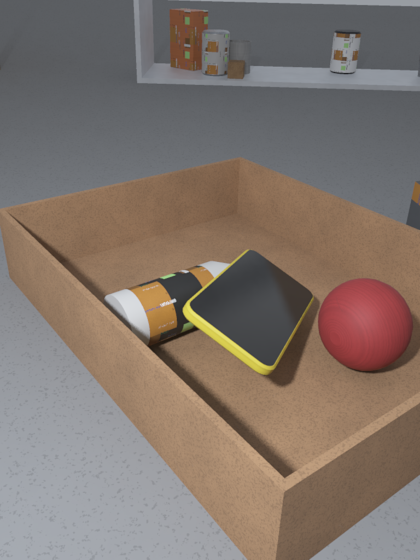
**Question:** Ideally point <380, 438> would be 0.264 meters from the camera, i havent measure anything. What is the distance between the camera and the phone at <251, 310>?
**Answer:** Its depth is about 0.42 meters.

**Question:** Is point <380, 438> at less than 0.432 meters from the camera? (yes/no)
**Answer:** yes

